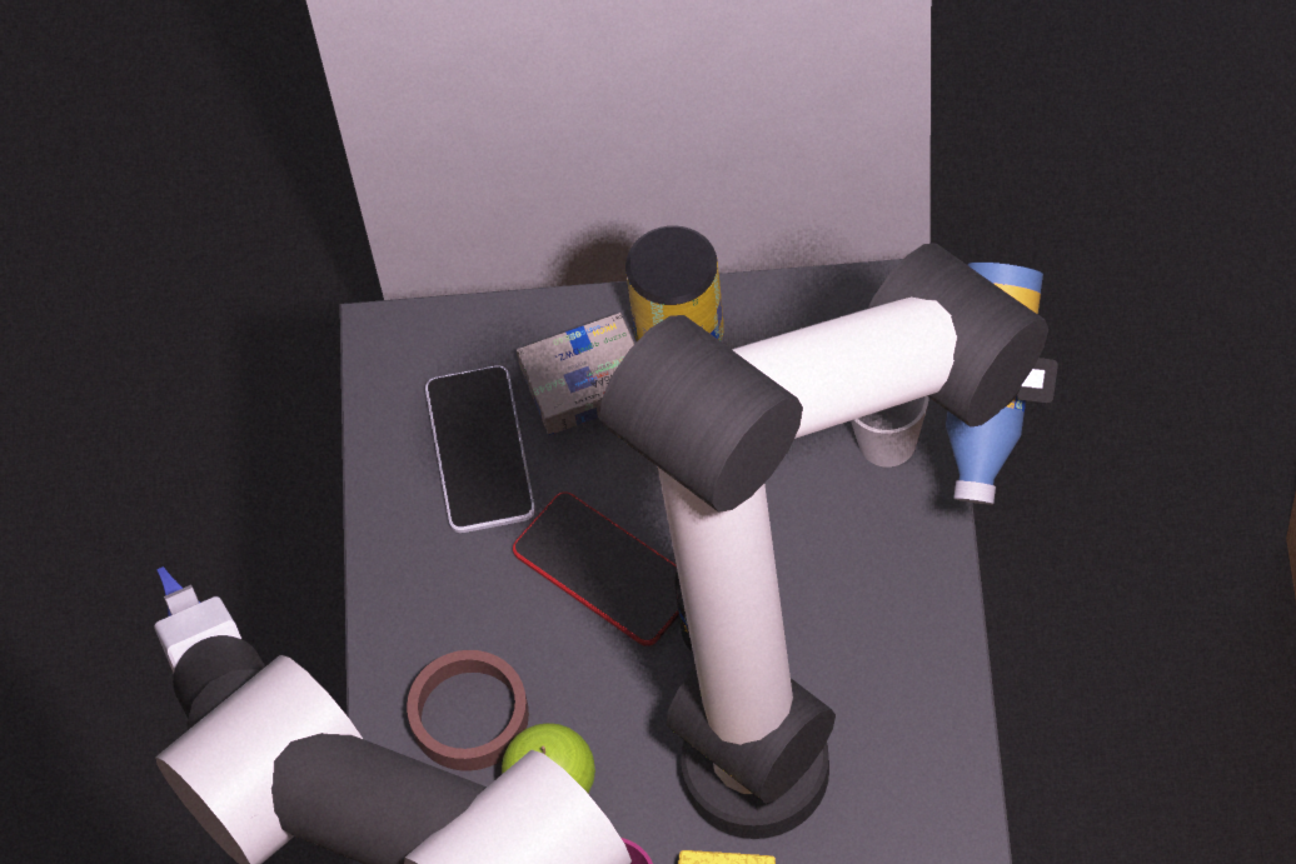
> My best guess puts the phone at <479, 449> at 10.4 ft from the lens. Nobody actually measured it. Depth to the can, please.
9.3 ft
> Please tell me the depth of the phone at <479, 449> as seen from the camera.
9.5 ft
